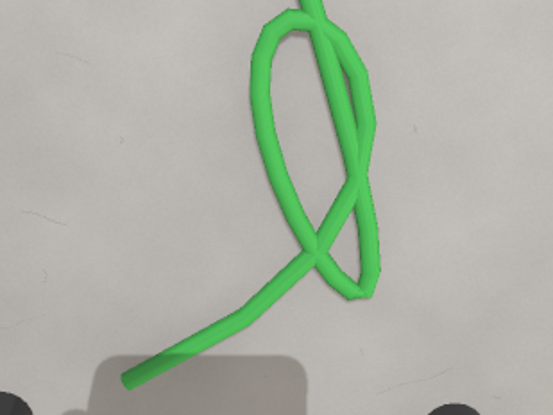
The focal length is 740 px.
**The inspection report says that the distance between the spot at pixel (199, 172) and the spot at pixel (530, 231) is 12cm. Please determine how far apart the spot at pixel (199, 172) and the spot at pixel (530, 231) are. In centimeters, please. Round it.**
12cm.

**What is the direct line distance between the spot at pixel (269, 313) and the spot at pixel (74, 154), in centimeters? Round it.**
About 9cm.

